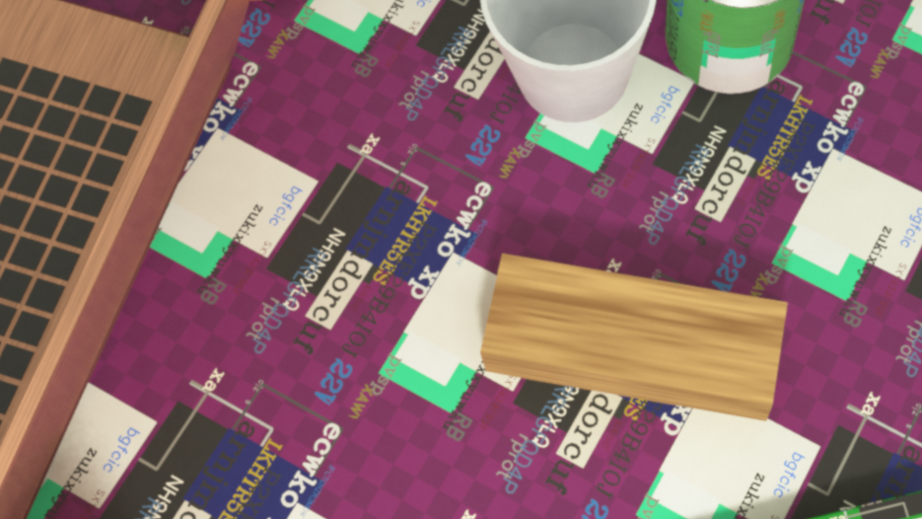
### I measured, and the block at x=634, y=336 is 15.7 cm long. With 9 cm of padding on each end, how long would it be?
33.7 cm

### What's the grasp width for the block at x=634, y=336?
6.4 cm

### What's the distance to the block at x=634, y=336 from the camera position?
82.4 cm

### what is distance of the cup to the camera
92.3 cm

